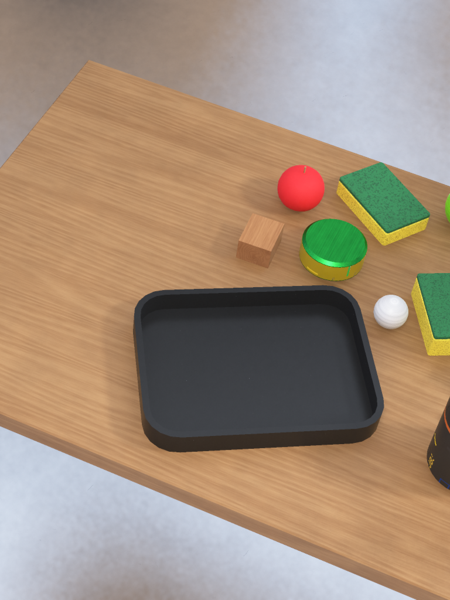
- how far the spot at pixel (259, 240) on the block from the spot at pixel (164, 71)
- 1.47 m
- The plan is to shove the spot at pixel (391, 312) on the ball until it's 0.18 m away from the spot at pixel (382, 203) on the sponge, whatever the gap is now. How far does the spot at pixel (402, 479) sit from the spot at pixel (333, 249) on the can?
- 0.32 m
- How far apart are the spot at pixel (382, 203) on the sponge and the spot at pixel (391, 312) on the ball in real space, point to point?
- 0.19 m
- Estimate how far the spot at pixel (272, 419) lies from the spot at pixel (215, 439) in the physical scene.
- 0.08 m
